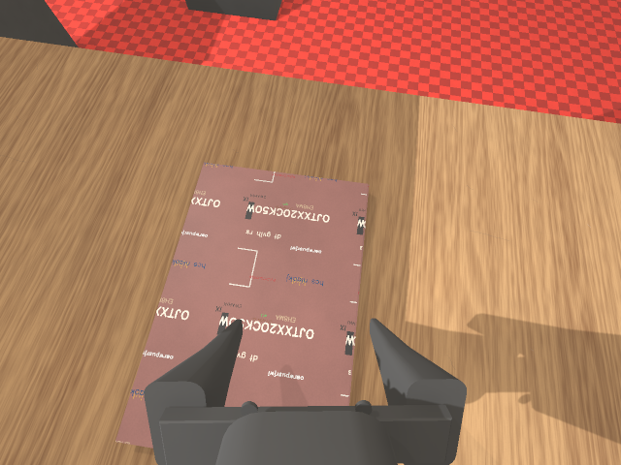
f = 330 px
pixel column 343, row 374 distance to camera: 18.4 centimeters
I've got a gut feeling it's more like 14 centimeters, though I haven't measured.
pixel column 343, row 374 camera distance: 18.4 centimeters
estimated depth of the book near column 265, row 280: 20.4 centimeters
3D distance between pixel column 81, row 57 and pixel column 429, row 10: 193.4 centimeters
